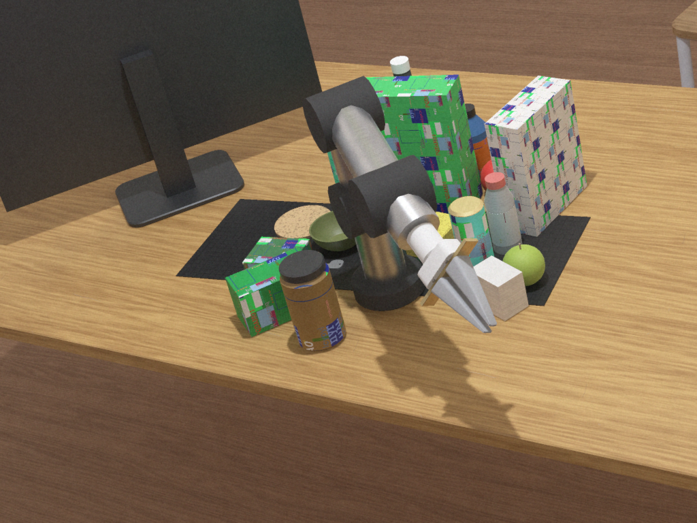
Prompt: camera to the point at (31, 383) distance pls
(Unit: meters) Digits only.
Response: 3.48

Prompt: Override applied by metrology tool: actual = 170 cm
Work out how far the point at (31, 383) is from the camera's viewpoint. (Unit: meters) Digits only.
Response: 1.7

